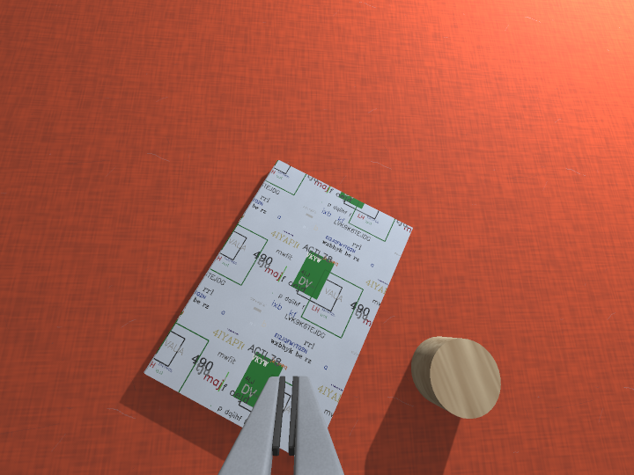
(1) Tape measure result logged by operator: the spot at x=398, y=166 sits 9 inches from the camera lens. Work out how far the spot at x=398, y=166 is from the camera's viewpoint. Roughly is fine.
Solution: The depth is 9 inches.
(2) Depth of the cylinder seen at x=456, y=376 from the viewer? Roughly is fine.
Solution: That's 7 inches.
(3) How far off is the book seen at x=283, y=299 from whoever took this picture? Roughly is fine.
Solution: It's 7 inches away.
